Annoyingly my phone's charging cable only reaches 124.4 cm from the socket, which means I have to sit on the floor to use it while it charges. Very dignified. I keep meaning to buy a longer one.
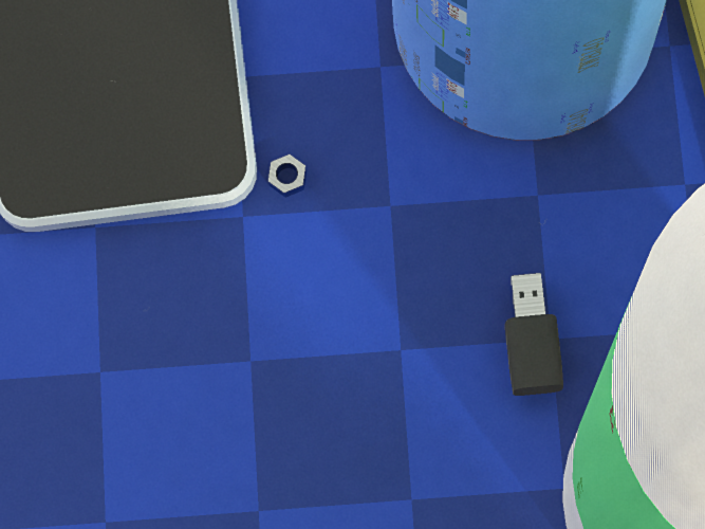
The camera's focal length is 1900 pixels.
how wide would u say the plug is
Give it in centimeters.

Around 1.4 cm.

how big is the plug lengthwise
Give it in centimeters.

Around 3.2 cm.

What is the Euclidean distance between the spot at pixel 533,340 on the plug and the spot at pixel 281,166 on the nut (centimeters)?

Around 8.6 cm.

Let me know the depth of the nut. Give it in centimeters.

Around 52.9 cm.

